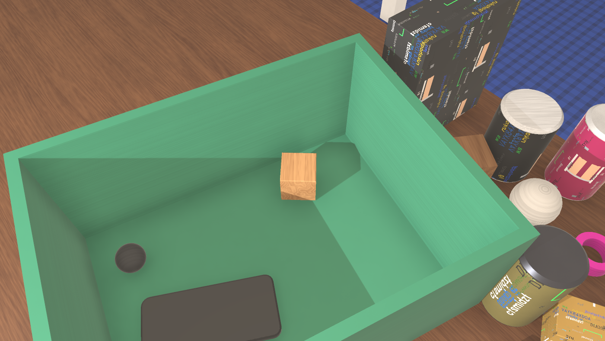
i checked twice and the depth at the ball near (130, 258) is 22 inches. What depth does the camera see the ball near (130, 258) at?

22 inches

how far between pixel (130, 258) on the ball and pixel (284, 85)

roughly 11.1 inches

